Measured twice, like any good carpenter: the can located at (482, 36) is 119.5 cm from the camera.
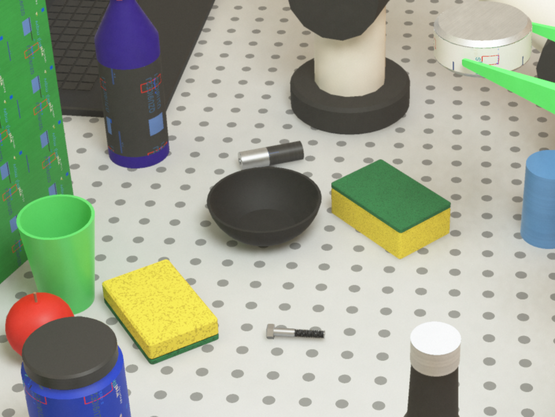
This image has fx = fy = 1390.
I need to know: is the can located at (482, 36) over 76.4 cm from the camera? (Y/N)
Y

